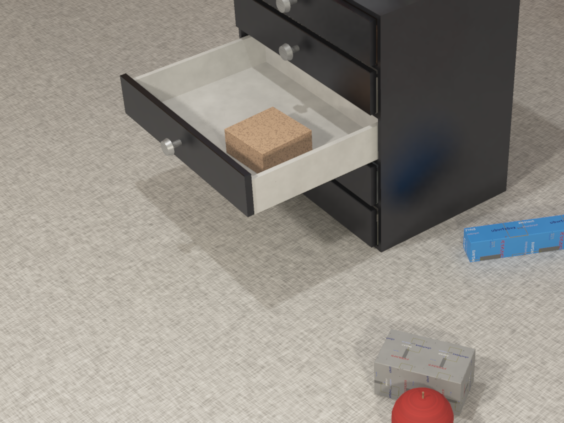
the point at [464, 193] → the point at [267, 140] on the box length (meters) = 0.38
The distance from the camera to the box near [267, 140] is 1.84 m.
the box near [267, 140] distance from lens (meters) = 1.84
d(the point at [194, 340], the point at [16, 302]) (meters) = 0.31
